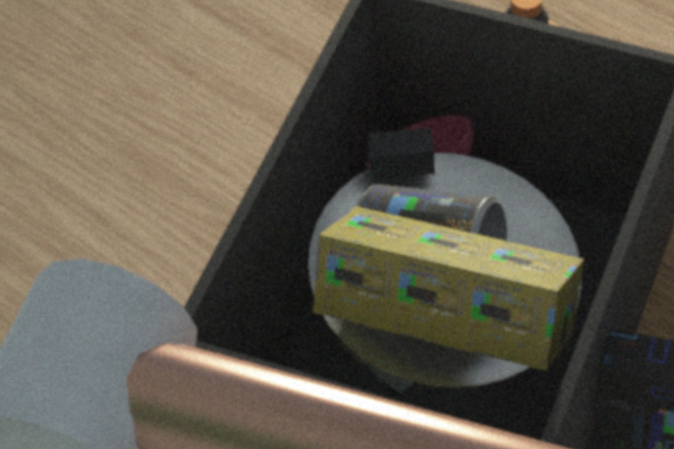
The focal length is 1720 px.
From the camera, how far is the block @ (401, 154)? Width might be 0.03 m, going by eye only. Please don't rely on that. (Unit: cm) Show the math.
Real size ≈ 3.9 cm
Opposite edges: (398, 130), (403, 175)
Size in pixels = √((403 − 398)² + (175 − 130)²) = 45 px
Depth = focal length × real size ÷ size in pixels = 1720 × 3.9 ÷ 45 = 149.1 cm
